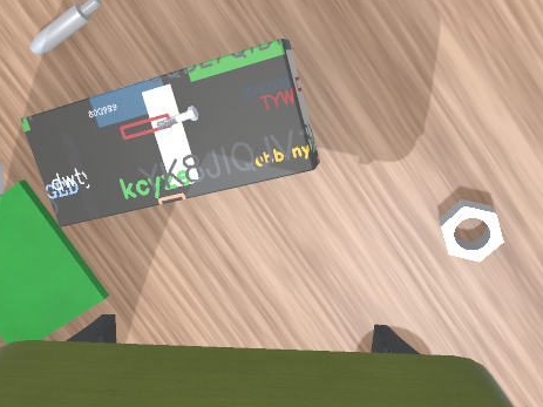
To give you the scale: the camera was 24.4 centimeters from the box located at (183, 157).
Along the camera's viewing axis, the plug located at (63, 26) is 25.1 centimeters out.
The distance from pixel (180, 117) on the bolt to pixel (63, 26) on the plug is 7.8 centimeters.
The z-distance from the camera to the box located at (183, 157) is 24.4 centimeters.
